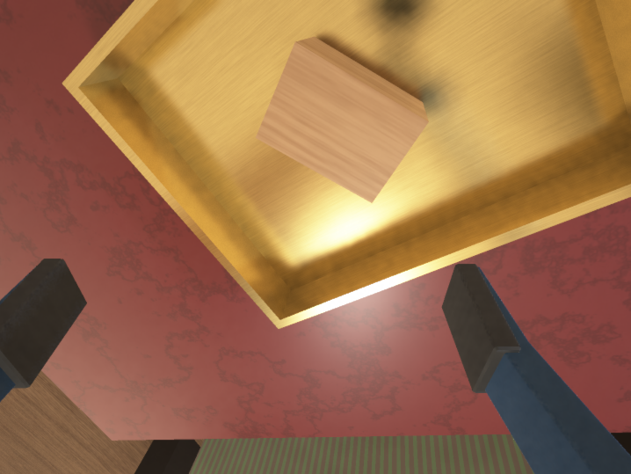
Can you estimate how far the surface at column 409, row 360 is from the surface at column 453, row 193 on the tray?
Roughly 0.159 metres.
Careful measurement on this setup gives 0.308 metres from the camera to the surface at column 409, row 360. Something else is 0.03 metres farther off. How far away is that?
That would be 0.338 metres.
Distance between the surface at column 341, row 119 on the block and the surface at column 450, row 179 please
I get 0.087 metres.
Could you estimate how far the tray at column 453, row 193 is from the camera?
Depth: 0.221 metres.
